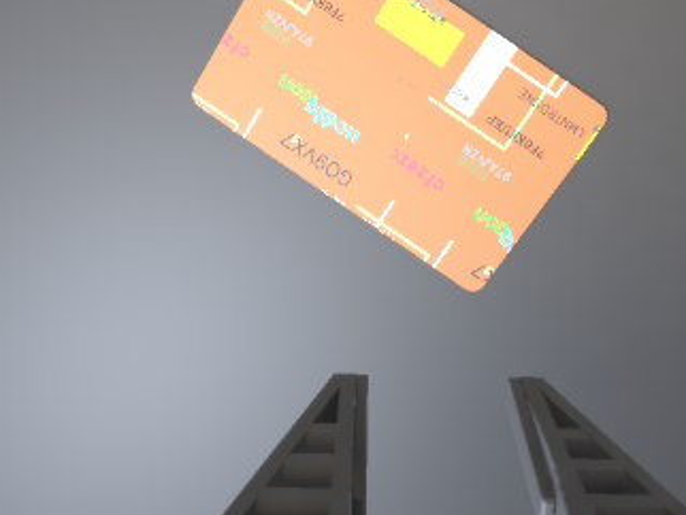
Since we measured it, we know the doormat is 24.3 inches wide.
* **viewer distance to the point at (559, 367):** 8.9 inches
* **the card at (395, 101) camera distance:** 8.5 inches
